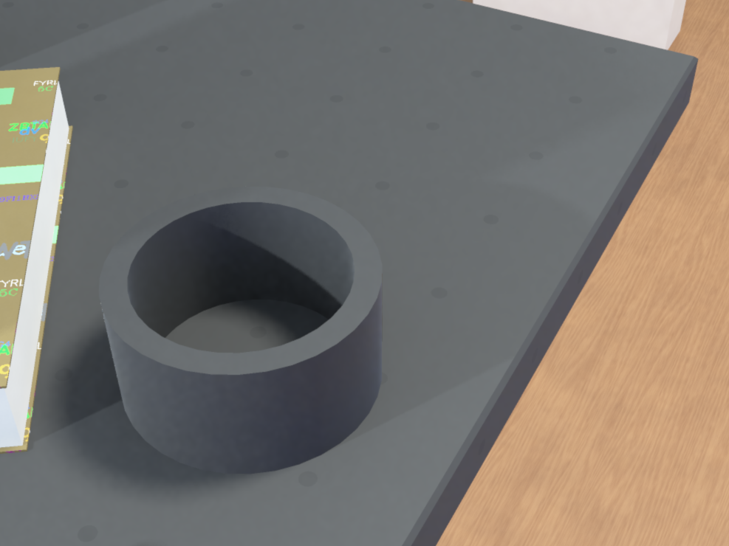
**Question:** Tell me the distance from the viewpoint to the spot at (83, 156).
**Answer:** 513 mm

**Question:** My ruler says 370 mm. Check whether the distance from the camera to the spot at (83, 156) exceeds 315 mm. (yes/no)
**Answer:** yes

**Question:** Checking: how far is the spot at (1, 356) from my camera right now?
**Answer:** 270 mm

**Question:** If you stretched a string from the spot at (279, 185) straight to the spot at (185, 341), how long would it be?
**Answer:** 72 mm

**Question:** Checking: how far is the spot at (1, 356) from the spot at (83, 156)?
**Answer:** 116 mm

